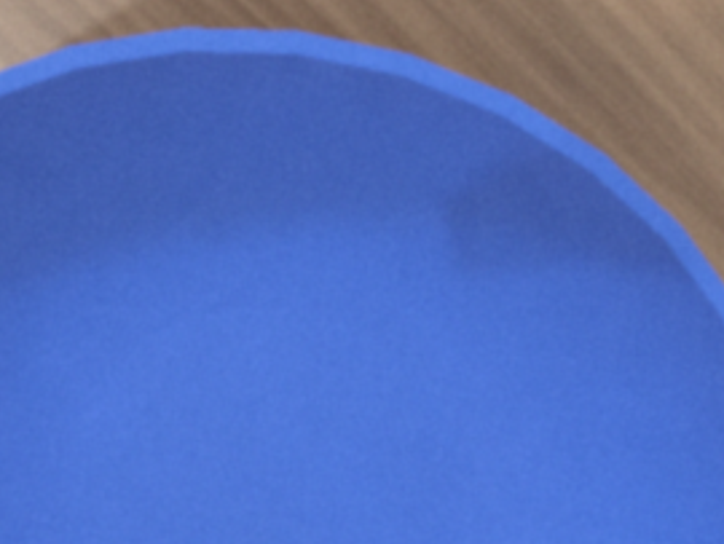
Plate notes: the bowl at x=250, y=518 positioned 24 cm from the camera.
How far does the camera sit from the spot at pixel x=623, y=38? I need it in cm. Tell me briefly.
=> The spot at pixel x=623, y=38 sits 22.1 cm from the camera.
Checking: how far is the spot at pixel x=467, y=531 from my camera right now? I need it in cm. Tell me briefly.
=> The distance from the camera to the spot at pixel x=467, y=531 is 24 cm.
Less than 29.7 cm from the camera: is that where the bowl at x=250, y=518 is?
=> Yep
